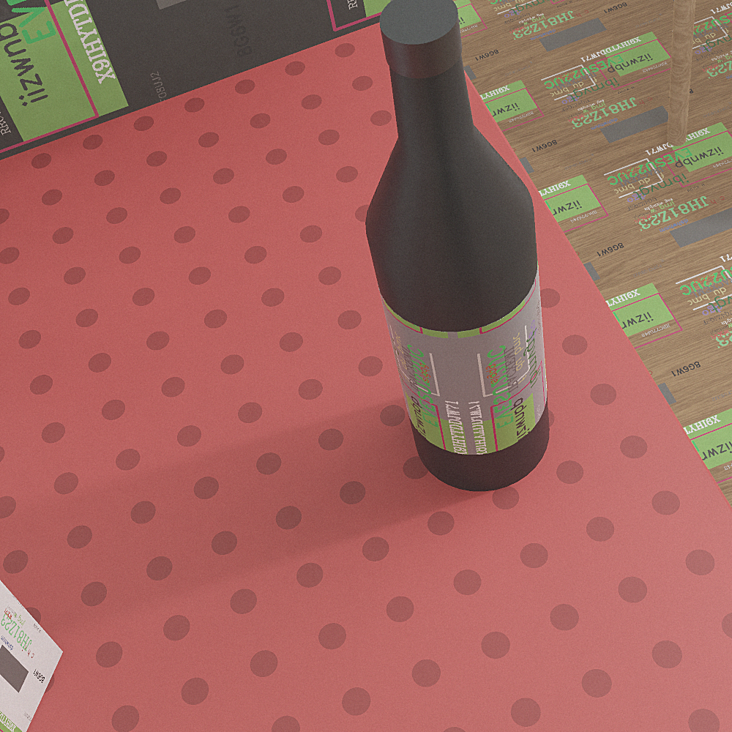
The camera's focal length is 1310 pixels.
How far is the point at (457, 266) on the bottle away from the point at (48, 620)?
In the real scene, the point at (457, 266) on the bottle and the point at (48, 620) are separated by 31.7 centimetres, point to point.
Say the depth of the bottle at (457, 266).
The bottle at (457, 266) sits 56.3 centimetres from the camera.
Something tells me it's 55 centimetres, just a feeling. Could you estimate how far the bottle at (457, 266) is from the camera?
The camera sees the bottle at (457, 266) at a depth of 56.3 centimetres.
